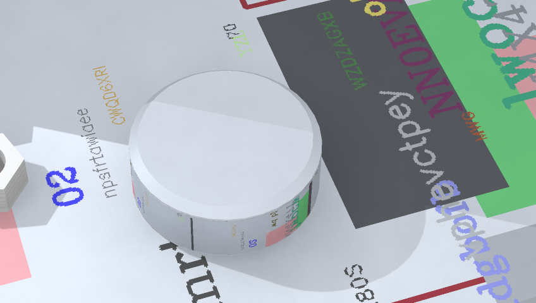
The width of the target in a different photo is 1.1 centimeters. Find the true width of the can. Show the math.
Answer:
Distance from the camera ~ 62.6 cm
Opposite edges: (130, 163), (320, 163)
Size in the image = 320 - 130 = 190 px
Focal length ~ 1440 px
Real size = distance from the camera * size in the image / focal length = 62.6 * 190 / 1440 = 8.3 cm
